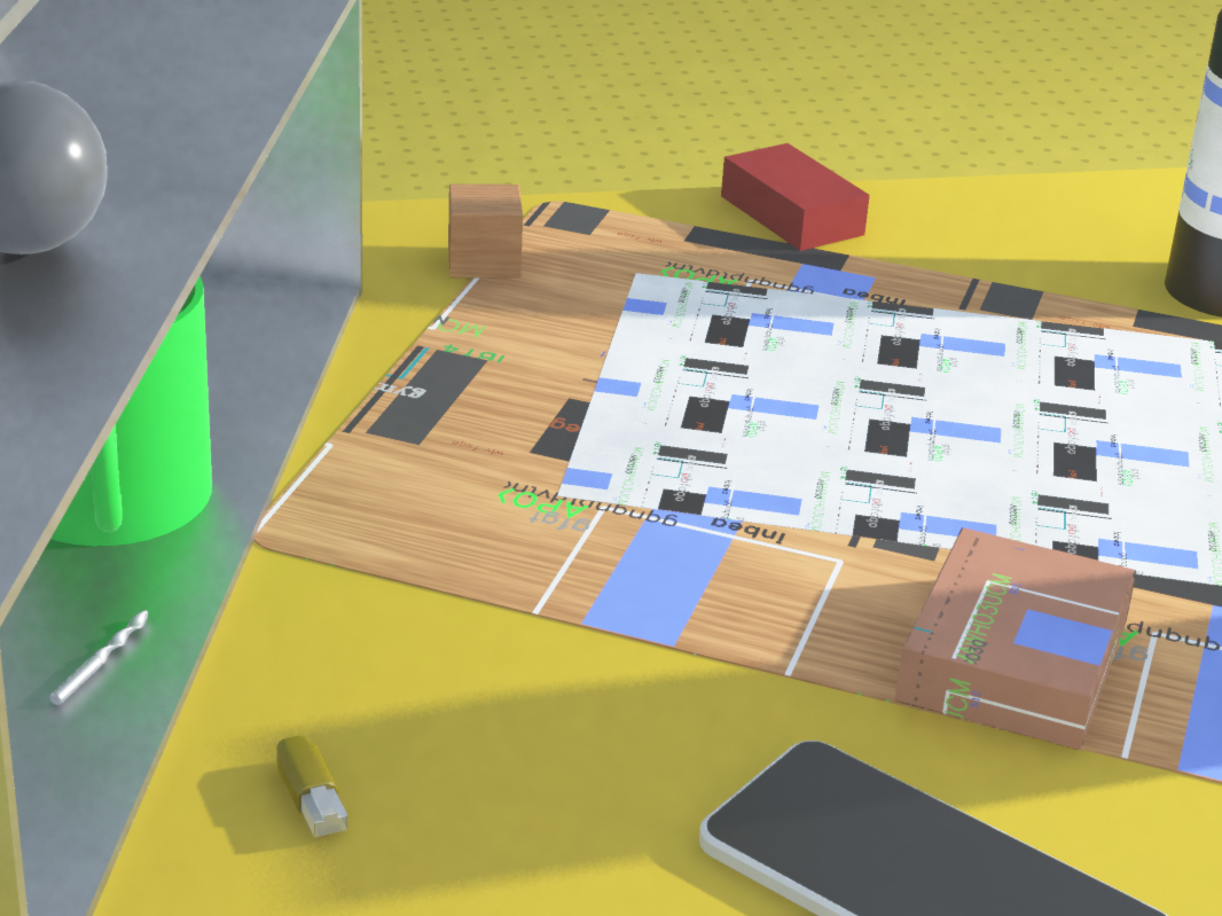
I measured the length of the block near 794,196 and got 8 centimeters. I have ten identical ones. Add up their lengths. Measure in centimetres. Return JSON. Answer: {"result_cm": 80}
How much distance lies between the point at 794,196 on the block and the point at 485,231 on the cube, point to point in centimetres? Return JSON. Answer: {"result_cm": 16}
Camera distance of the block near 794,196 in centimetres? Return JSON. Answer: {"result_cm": 117}
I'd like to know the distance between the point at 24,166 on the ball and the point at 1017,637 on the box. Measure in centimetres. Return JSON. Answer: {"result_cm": 39}
